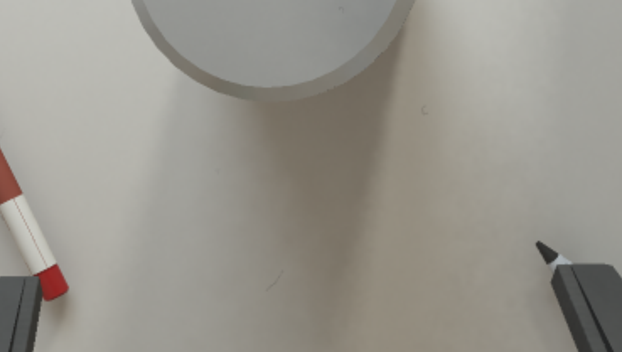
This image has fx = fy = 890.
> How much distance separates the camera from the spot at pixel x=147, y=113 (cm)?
33.3 cm.
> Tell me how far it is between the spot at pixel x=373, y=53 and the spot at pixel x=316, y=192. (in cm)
12.4 cm.
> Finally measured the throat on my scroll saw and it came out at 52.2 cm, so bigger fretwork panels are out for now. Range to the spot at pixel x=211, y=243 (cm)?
34.1 cm.
